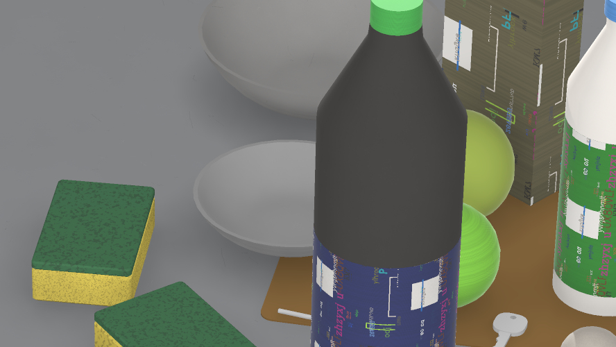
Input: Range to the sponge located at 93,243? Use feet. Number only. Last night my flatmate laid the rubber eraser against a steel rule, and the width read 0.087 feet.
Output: 7.1
